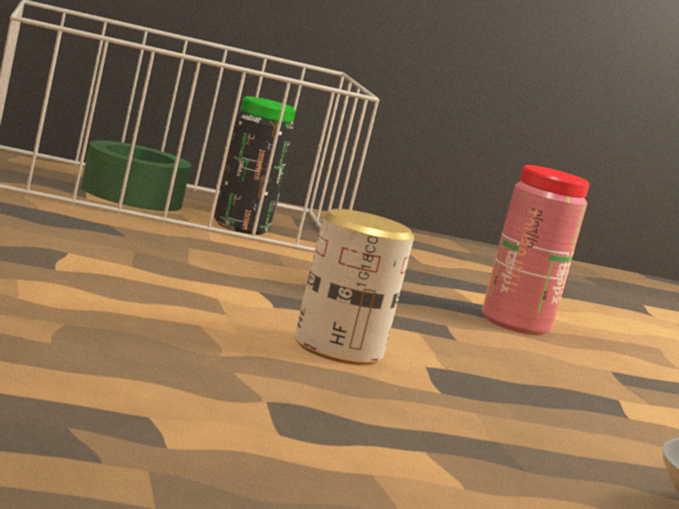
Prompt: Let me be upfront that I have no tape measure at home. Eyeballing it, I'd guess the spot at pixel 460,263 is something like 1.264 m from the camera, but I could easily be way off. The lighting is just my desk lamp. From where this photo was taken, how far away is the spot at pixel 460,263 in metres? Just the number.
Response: 1.715

